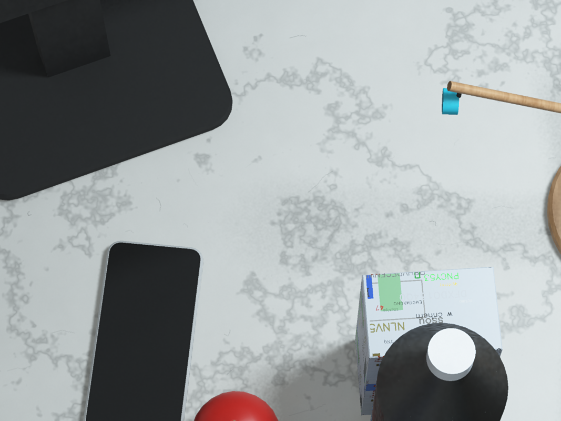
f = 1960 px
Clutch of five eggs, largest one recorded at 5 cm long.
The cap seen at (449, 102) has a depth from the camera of 139 cm.
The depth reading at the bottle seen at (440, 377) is 124 cm.
